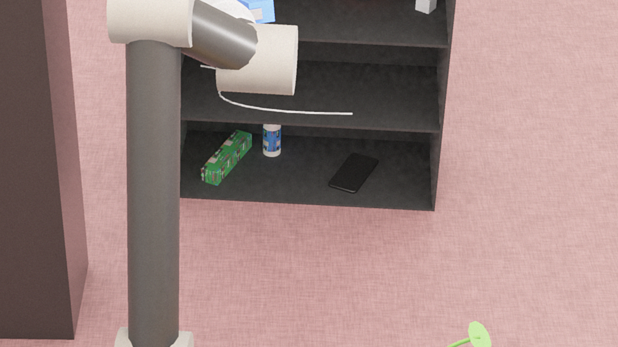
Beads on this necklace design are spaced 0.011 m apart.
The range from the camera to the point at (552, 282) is 3.17 m.
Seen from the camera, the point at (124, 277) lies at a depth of 3.14 m.
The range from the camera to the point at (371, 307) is 3.08 m.
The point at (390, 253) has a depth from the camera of 3.24 m.
